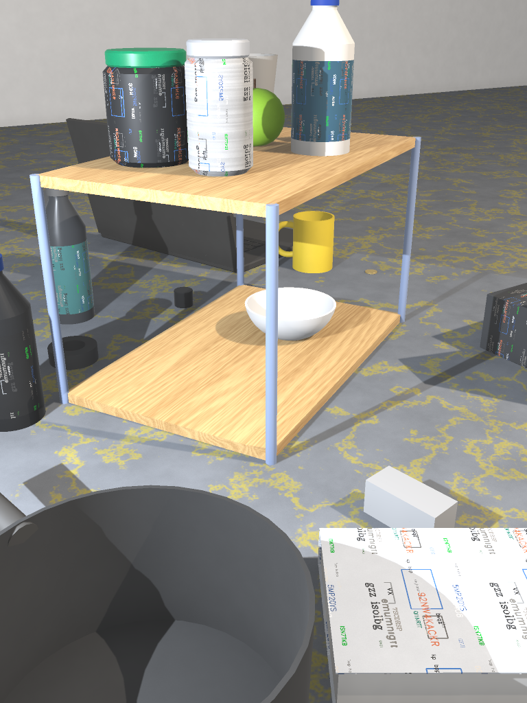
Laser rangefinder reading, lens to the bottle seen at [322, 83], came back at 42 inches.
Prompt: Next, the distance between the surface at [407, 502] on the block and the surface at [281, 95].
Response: ~168.5 inches

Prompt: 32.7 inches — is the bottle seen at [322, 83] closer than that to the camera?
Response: nope

